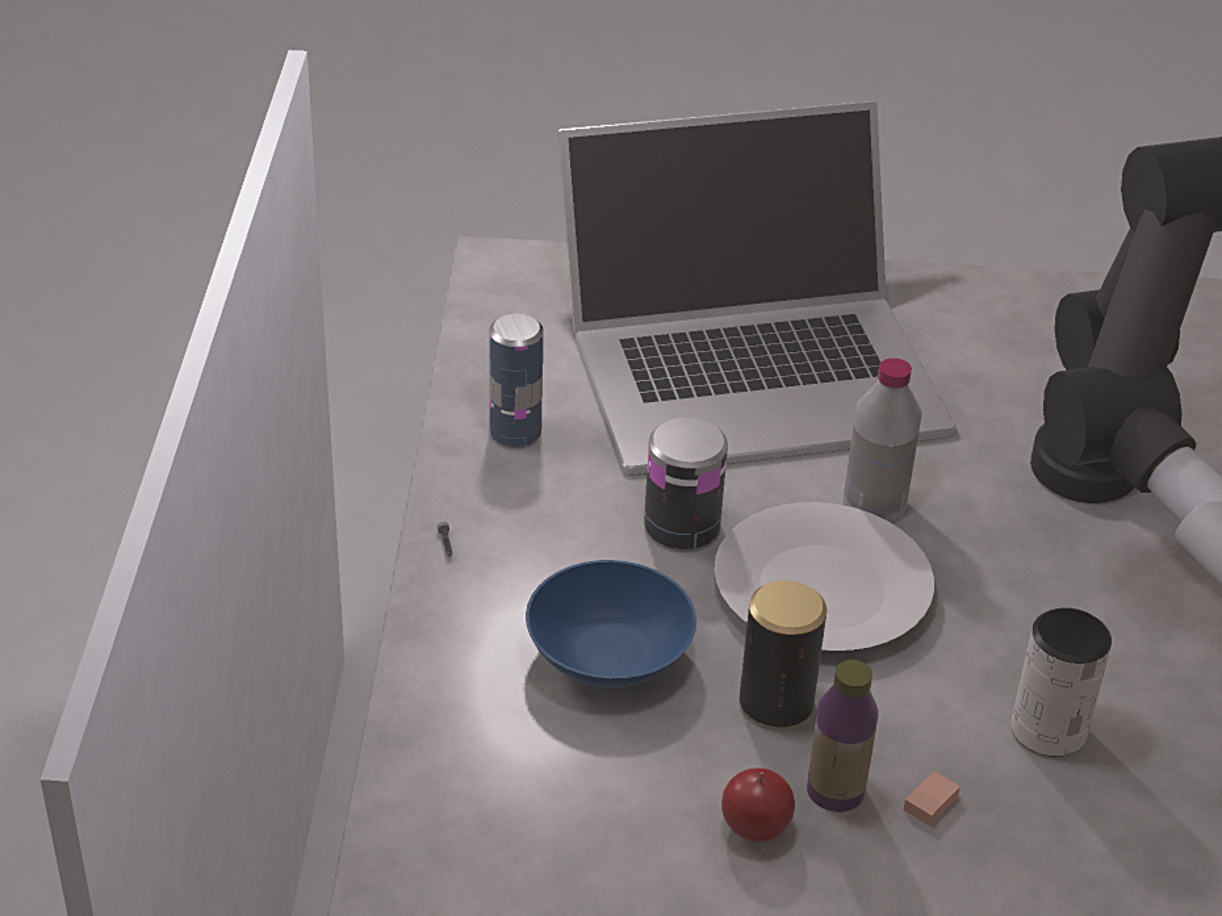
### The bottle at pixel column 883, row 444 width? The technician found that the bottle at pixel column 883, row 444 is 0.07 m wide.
0.07 m

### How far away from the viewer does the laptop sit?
~2.64 m

